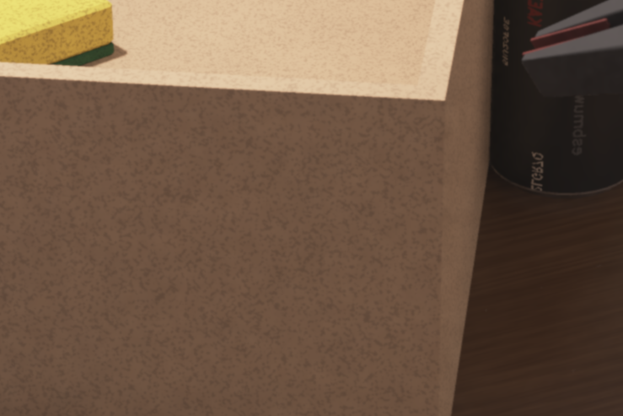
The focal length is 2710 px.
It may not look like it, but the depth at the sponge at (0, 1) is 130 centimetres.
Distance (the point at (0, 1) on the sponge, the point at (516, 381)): 37 centimetres
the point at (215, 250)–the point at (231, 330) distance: 3 centimetres
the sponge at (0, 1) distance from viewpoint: 130 centimetres
